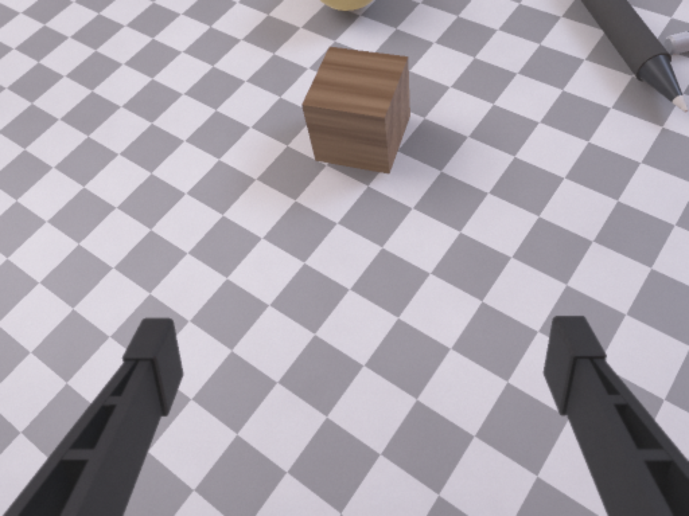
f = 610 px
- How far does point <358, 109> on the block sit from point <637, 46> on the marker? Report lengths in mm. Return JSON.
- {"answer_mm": 125}
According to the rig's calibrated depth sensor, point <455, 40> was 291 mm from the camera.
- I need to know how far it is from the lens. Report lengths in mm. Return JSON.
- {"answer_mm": 291}
